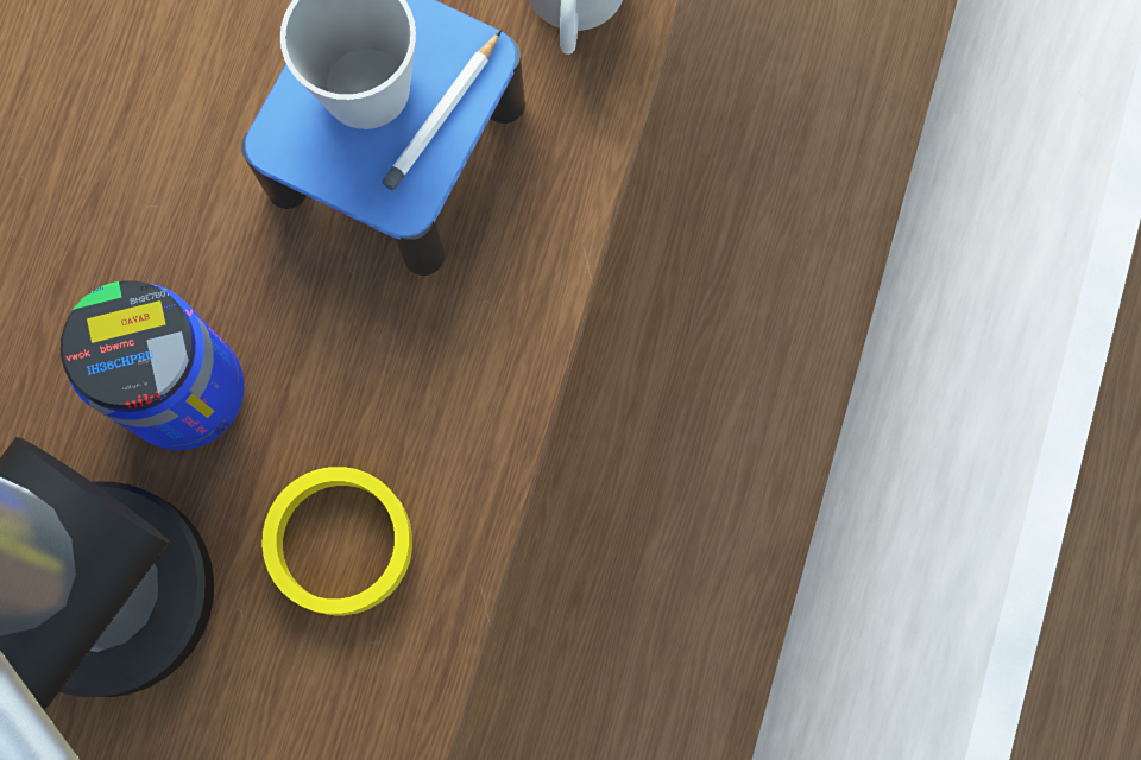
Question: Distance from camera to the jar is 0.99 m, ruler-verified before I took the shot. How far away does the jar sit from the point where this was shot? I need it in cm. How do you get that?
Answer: Distance ≈ 99.0 cm (given)
There's nothing to calculate: the depth is 99.0 cm.
